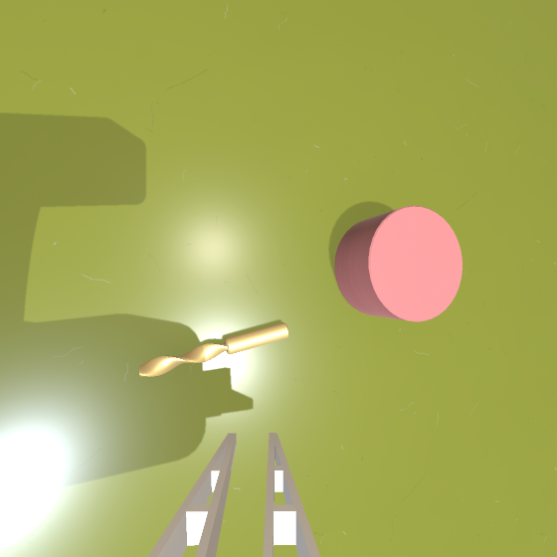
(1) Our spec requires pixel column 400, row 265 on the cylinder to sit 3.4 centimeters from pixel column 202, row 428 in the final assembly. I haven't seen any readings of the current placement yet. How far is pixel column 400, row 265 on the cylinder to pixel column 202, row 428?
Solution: 11.4 centimeters
